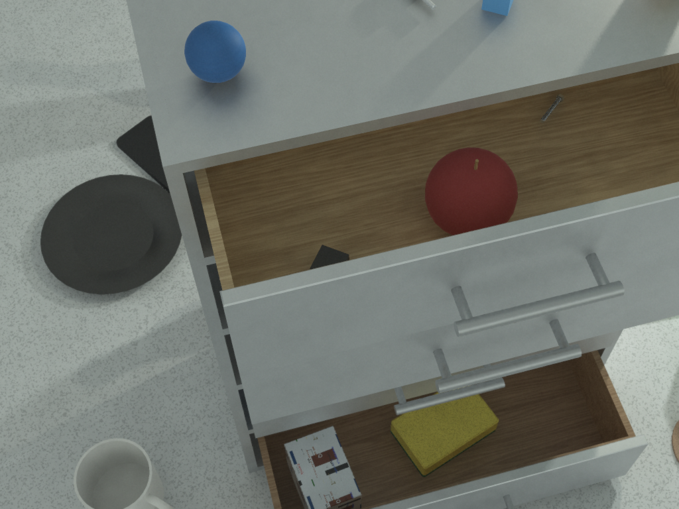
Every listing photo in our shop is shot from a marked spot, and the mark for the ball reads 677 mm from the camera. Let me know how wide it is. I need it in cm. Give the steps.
Depth = 67.7 cm (given)
Edge pixels: (184, 51), (245, 51)
Apparent span = 245 − 184 = 61 px
Focal length ≈ 980 px
Actual span = depth × apparent span ÷ focal length = 67.7 × 61 ÷ 980 = 4.2 cm
